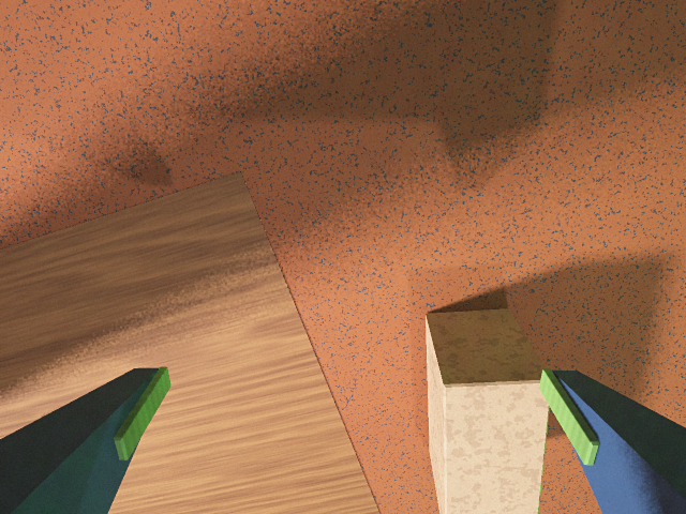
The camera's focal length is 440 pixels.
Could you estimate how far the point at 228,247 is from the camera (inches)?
Around 7.7 inches
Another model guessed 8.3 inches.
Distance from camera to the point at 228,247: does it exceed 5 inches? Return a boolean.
True
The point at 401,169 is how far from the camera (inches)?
Around 7.1 inches
